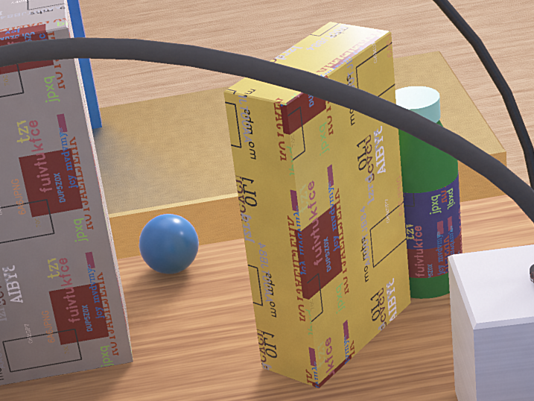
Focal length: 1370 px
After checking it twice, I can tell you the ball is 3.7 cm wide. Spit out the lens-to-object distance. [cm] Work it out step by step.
True size = 3.7 cm (from the question)
Edge pixels: (139, 244), (198, 244)
Apparent size = 198 - 139 = 59 px
Distance from the camera = focal length * true size / apparent size = 1370 * 3.7 / 59 = 85.9 cm
